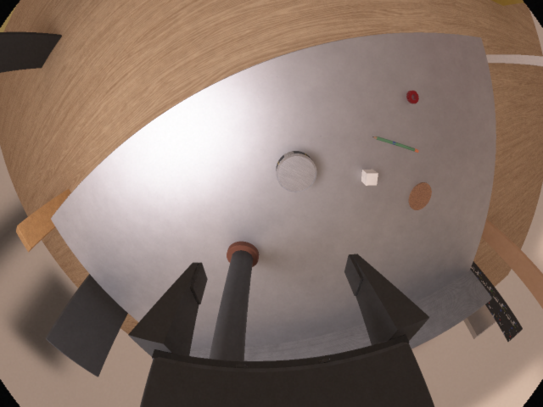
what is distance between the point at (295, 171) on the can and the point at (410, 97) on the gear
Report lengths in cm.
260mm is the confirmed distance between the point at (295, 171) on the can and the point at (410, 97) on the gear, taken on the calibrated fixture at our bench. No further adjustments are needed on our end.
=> 26 cm
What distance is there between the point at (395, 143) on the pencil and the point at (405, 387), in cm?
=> 37.8 cm
